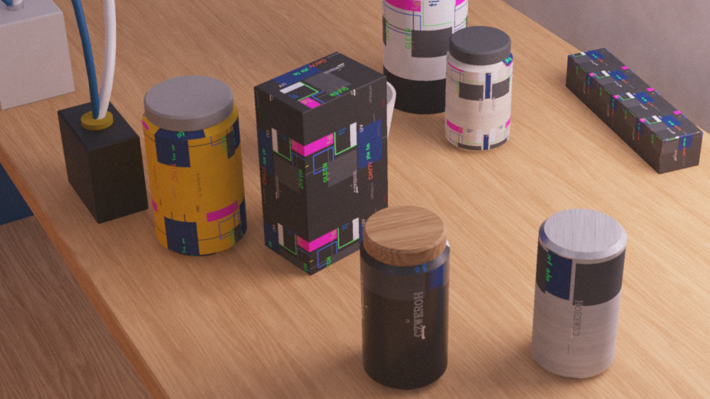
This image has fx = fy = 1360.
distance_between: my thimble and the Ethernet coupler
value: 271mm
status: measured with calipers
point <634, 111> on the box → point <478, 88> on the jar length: 160mm
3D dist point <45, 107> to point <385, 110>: 458mm
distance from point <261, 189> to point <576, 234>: 304mm
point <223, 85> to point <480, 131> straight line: 285mm
